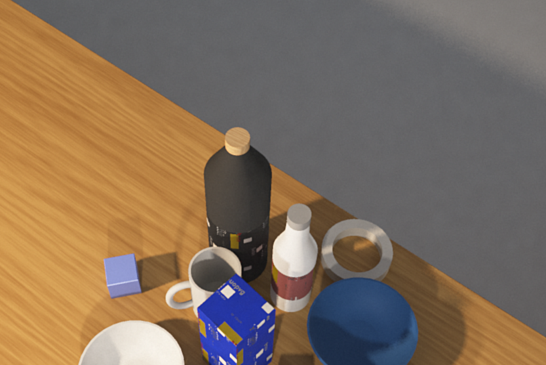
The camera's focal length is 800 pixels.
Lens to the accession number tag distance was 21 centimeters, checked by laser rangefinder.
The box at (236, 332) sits 96 centimeters from the camera.
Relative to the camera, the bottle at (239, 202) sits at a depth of 100 centimeters.
